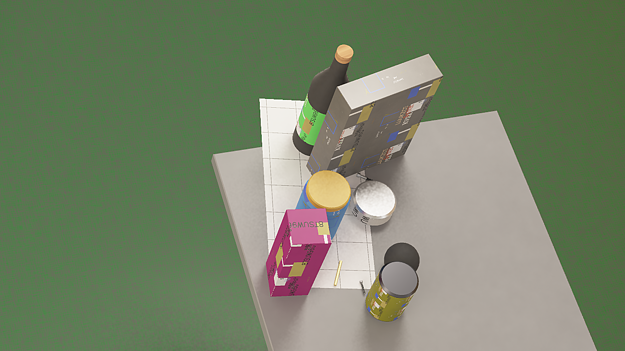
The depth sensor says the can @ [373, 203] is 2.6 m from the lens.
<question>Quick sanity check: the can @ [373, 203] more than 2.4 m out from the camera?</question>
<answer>yes</answer>
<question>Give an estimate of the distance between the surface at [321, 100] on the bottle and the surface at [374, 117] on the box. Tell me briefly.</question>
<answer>Straight line: 0.1 m.</answer>
